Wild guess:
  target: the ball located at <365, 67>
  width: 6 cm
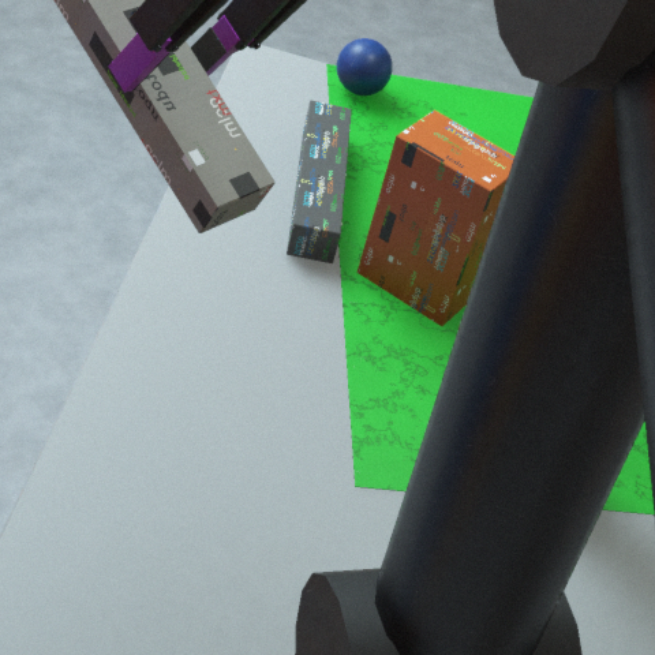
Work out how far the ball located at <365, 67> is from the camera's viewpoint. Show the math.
Actual span ≈ 5.7 cm
Edges: (337, 66), (392, 66)
Span in pixels = 392 − 337 = 55 px
Focal length ≈ 1230 px
Depth = focal length × actual span ÷ span in pixels = 1230 × 5.7 ÷ 55 = 127.5 cm
